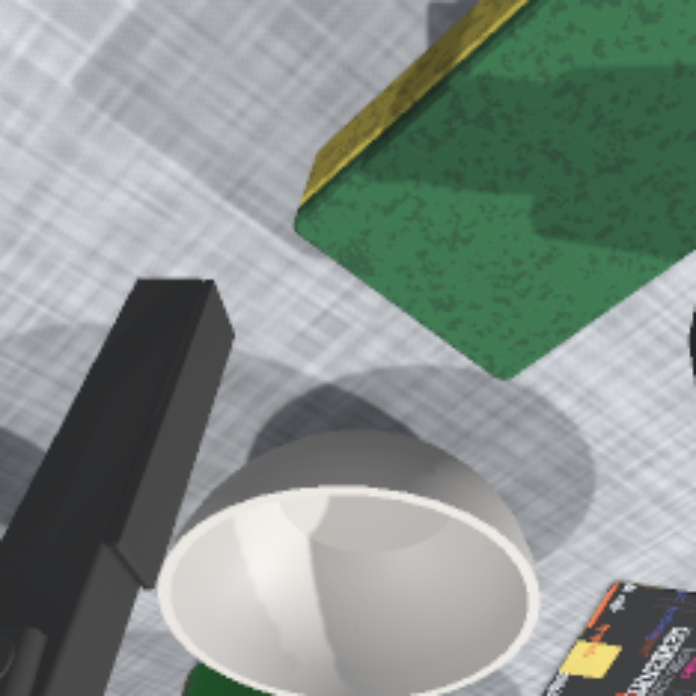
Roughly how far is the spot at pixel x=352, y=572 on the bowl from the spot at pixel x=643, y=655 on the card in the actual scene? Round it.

The distance is about 0.11 metres.

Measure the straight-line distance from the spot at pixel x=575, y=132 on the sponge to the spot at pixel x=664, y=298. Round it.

I get 0.08 metres.

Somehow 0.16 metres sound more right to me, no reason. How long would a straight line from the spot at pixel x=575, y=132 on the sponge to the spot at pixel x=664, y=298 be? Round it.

About 0.08 metres apart.

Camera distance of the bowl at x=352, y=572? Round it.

That's 0.28 metres.

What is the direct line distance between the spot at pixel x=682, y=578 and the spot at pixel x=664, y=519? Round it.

Just about 0.03 metres.

